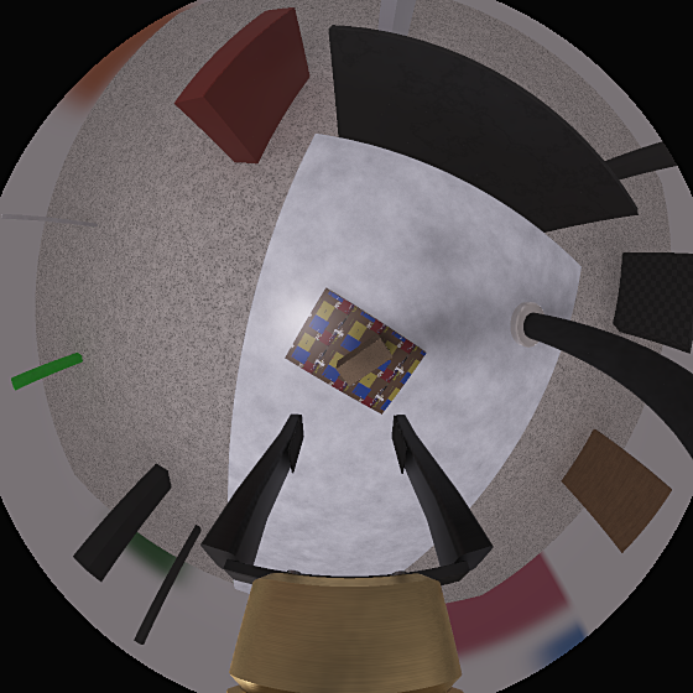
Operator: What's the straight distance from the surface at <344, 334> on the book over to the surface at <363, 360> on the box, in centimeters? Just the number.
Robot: 5.9
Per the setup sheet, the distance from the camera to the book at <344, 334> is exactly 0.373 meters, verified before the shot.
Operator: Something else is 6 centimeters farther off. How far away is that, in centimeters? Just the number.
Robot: 43.3
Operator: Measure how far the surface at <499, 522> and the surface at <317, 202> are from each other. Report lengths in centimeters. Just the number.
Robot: 284.4
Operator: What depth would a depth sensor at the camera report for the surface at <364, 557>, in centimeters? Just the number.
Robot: 55.2
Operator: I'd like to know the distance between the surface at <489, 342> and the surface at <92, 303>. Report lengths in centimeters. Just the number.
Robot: 253.6
